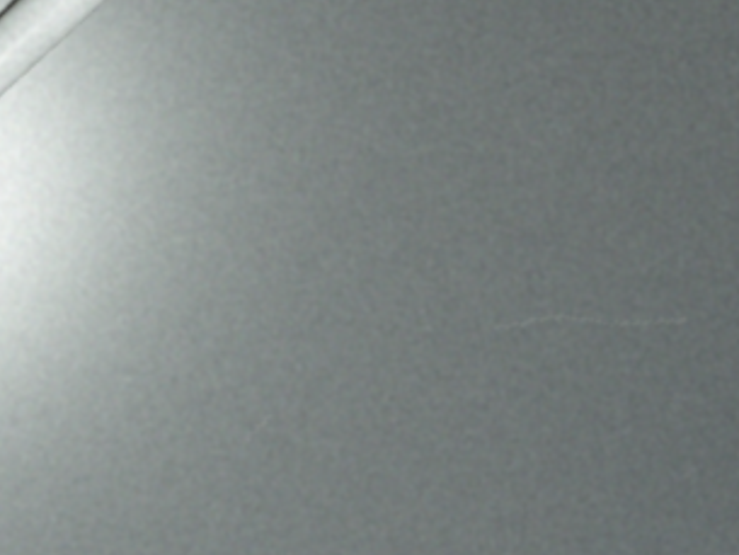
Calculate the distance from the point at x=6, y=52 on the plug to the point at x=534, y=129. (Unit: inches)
about 2.6 inches
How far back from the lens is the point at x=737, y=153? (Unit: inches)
about 7 inches
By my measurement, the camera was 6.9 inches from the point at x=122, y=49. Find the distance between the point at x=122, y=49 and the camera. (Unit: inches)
6.9 inches
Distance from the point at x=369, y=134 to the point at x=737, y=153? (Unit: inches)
about 1.7 inches
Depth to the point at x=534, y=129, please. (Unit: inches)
about 7 inches
